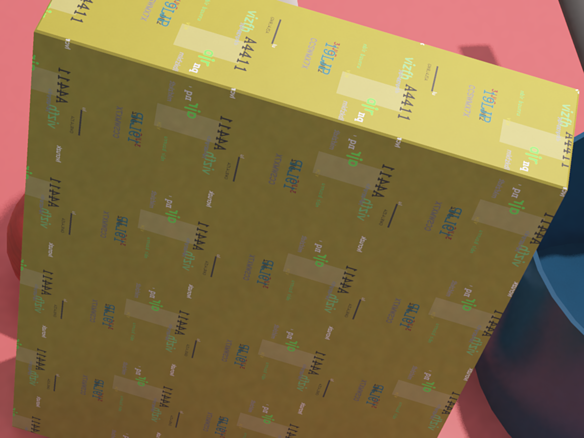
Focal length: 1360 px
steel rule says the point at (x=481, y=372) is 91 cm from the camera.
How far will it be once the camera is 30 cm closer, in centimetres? 61 cm
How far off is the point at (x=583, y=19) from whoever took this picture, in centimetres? 94.9 cm
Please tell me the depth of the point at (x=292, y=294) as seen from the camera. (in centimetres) 67.2 cm
